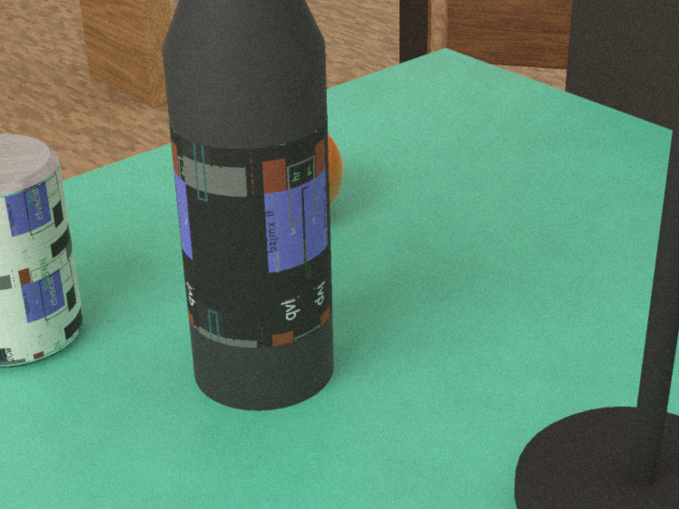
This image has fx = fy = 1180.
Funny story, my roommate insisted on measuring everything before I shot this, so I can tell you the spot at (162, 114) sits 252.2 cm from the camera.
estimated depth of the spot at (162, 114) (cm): 252.2
